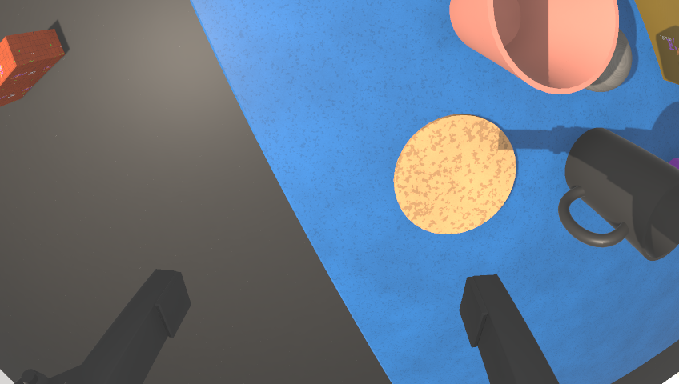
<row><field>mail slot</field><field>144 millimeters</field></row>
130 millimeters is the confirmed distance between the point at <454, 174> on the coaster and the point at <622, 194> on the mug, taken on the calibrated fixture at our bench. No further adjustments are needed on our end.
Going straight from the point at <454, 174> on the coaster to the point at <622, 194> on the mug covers 130 millimeters.
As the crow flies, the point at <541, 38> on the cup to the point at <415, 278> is 223 millimeters.
